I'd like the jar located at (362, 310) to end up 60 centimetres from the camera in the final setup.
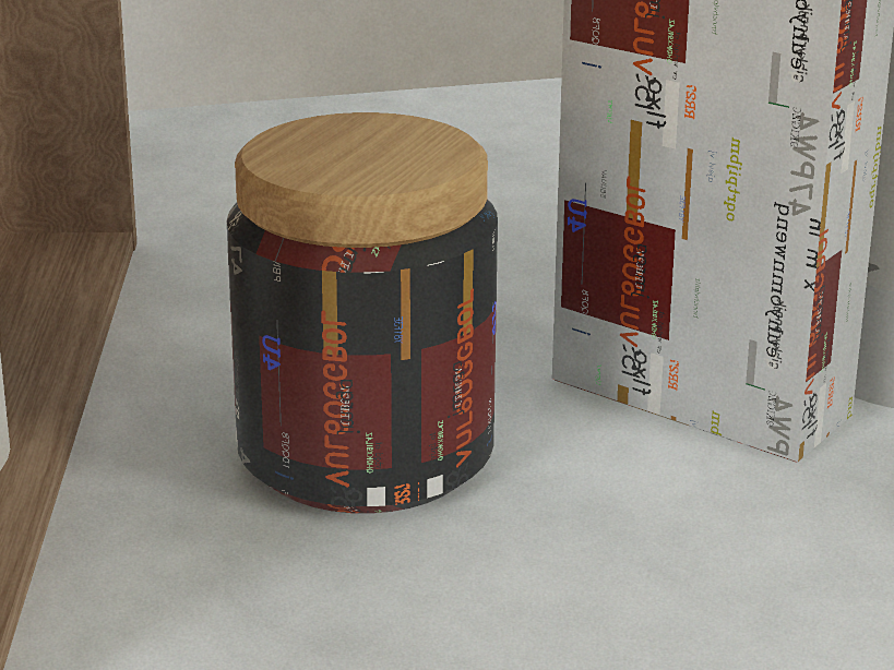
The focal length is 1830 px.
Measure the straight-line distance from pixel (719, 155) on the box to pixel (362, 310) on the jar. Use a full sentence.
The direct distance between pixel (719, 155) on the box and pixel (362, 310) on the jar works out to 11.9 centimetres.

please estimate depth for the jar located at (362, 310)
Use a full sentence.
Along the camera's viewing axis, the jar located at (362, 310) is 49.7 centimetres out.

